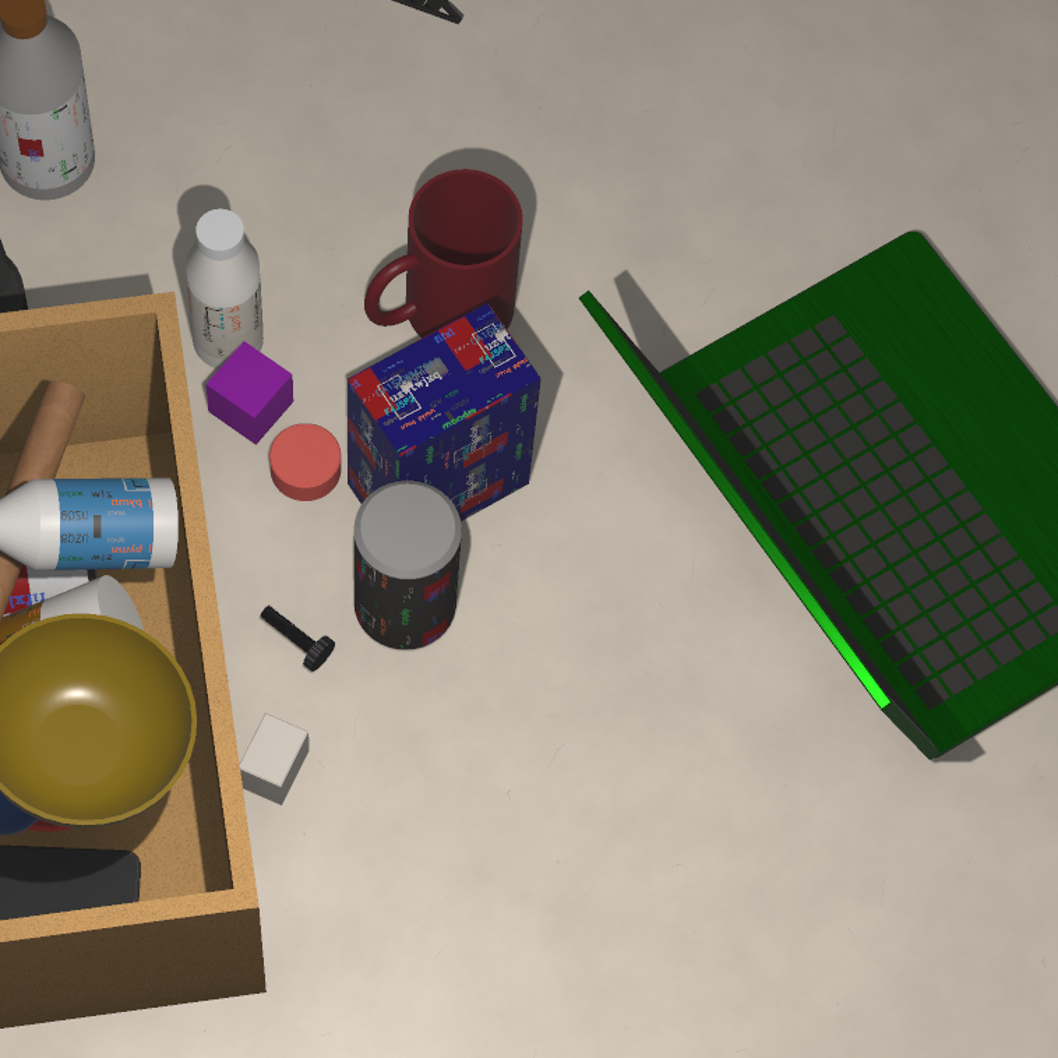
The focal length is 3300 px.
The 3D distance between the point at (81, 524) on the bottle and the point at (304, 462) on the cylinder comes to 0.2m.
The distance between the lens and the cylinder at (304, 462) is 2.1m.
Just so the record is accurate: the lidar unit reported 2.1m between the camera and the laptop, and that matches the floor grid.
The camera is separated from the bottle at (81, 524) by 1.9m.
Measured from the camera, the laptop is 2.1m away.
